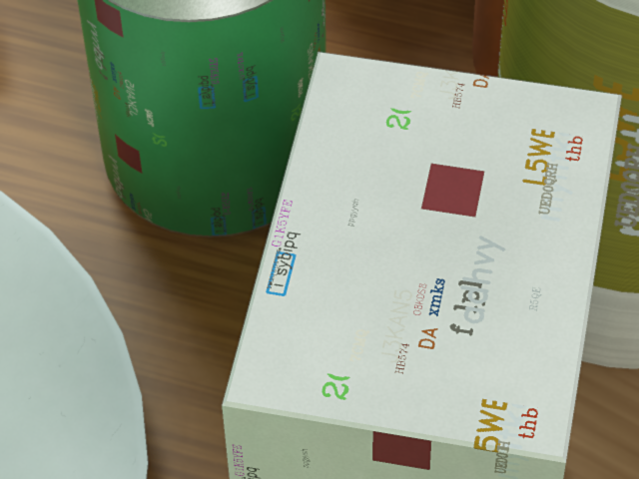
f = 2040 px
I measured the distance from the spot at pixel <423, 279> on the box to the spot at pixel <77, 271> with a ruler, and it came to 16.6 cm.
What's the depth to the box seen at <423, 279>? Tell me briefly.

34.7 cm.

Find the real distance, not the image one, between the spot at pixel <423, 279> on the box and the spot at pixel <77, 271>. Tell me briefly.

Straight line: 16.6 cm.

